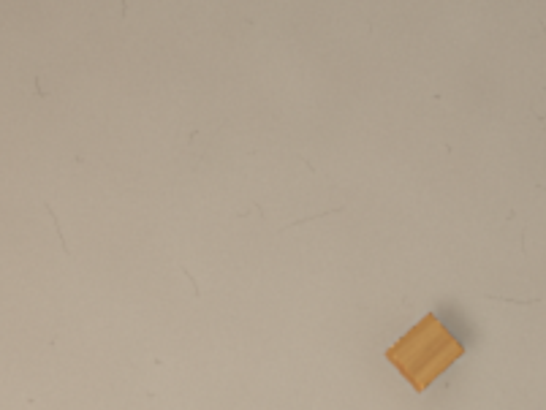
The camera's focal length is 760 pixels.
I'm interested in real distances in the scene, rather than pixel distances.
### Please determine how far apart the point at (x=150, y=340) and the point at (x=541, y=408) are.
228mm

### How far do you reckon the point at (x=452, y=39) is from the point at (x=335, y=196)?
137mm

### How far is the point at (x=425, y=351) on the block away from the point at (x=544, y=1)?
264mm

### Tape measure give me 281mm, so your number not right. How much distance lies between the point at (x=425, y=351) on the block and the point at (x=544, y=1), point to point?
281mm

